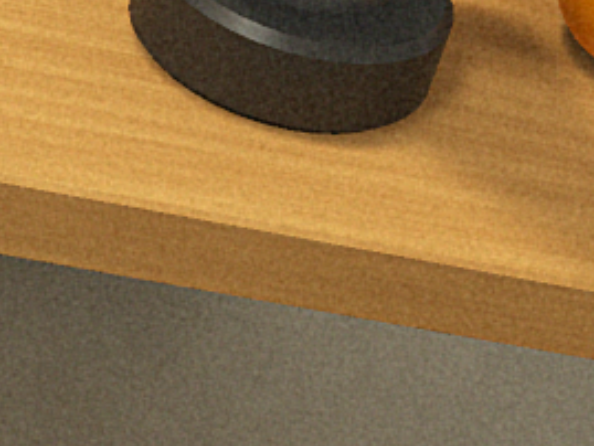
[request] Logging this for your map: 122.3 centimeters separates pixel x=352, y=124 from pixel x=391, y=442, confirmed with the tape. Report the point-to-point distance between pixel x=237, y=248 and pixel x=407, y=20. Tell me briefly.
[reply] A string stretched from pixel x=237, y=248 to pixel x=407, y=20 would measure 13.2 centimeters.
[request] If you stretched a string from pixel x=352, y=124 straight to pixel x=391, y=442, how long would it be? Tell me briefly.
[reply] Between pixel x=352, y=124 and pixel x=391, y=442, the distance is 122.3 centimeters.
